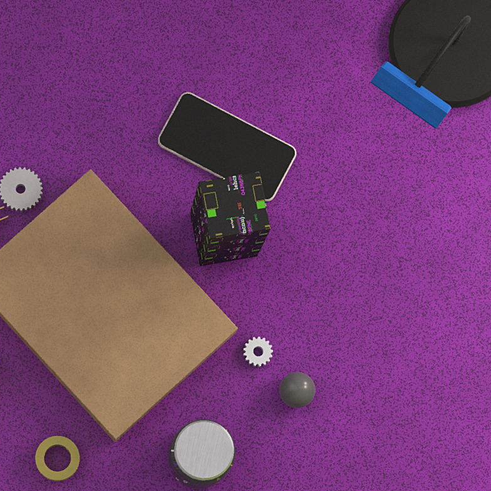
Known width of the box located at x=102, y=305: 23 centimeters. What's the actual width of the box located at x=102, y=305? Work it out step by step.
True size: about 23.0 cm (as stated)
Answer: 23.0 cm
